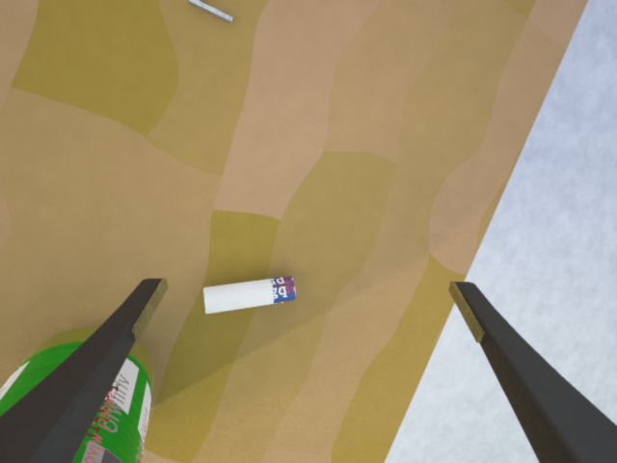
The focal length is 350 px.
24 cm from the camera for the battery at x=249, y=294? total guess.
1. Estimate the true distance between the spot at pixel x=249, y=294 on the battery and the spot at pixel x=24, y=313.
Measured point to point, the spot at pixel x=249, y=294 on the battery and the spot at pixel x=24, y=313 are 11 cm apart.
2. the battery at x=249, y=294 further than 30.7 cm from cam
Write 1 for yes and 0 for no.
0
